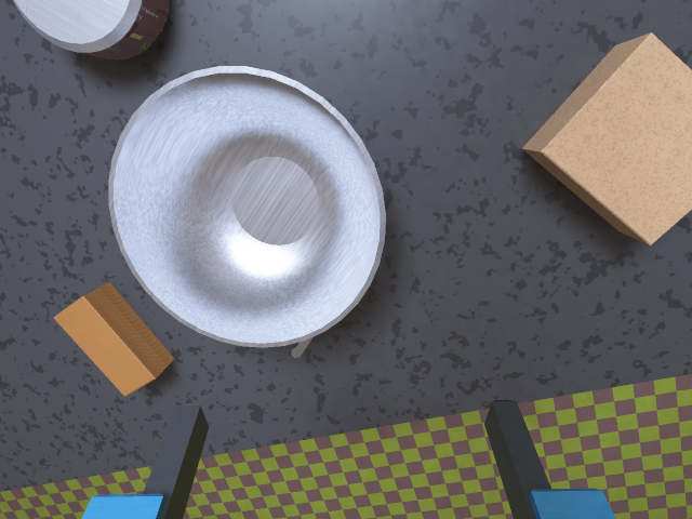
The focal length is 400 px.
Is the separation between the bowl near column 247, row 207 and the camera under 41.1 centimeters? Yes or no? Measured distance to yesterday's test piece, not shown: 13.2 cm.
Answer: Yes
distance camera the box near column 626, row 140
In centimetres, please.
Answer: Maybe 21 centimeters.
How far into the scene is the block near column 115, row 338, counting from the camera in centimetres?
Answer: Roughly 29.6 centimeters from the viewpoint.
